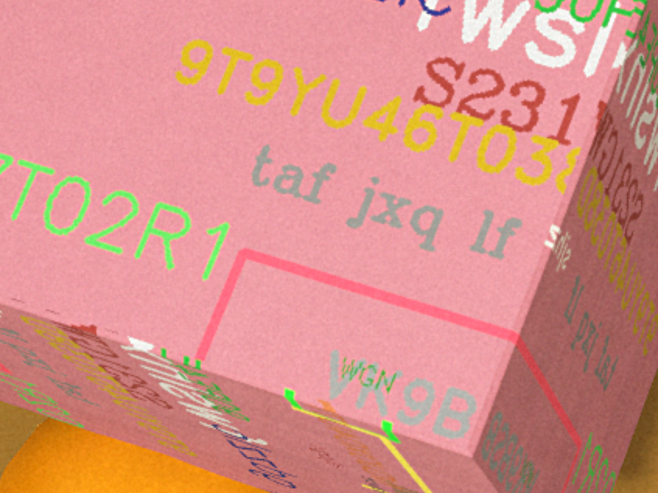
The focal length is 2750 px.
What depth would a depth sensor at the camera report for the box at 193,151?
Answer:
0.338 m
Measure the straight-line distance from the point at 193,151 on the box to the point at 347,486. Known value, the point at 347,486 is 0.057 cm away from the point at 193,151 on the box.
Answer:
I think there's been a mix-up: it looks like 0.057 m, not 0.057 cm.
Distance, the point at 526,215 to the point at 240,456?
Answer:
0.073 m
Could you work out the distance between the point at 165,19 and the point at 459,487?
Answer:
0.069 m
